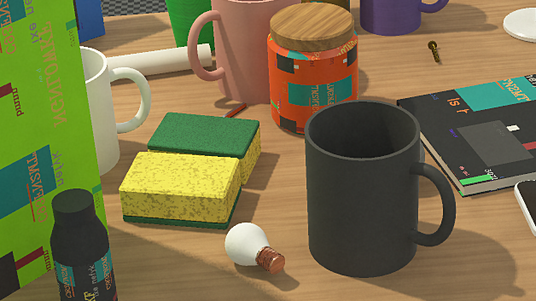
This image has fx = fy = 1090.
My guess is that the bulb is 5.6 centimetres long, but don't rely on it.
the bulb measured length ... 5 centimetres
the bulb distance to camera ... 85.5 centimetres
